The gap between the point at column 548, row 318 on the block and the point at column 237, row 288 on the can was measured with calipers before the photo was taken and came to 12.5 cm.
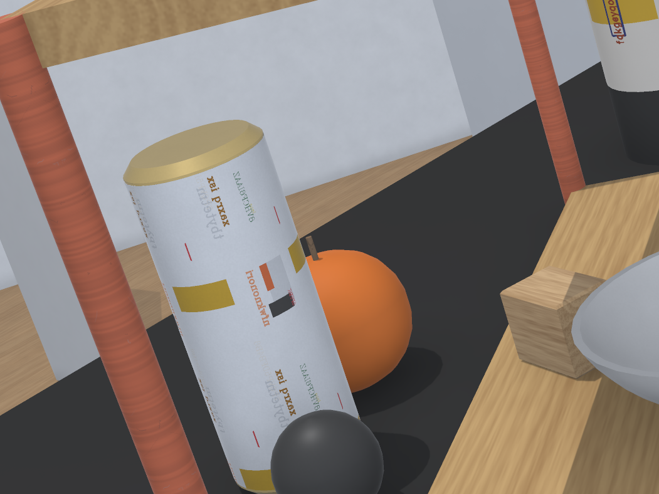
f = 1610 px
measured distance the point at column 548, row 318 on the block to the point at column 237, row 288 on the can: 12.5 cm
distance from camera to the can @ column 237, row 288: 62.6 cm
